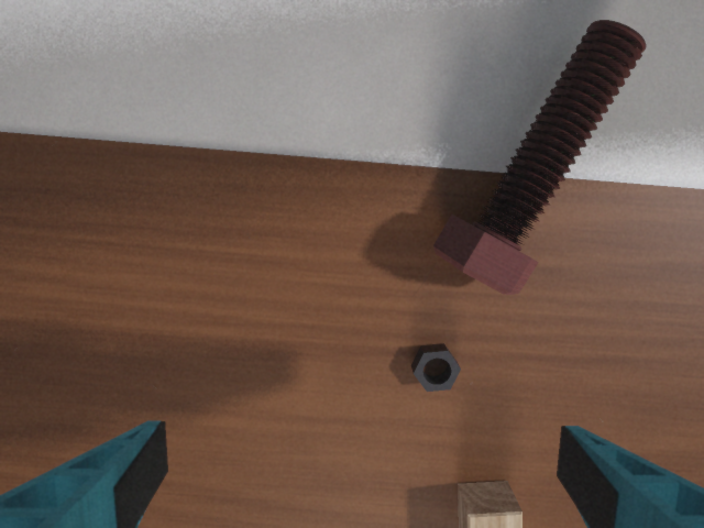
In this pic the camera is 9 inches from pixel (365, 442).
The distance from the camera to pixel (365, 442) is 9 inches.
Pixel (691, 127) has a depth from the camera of 8 inches.
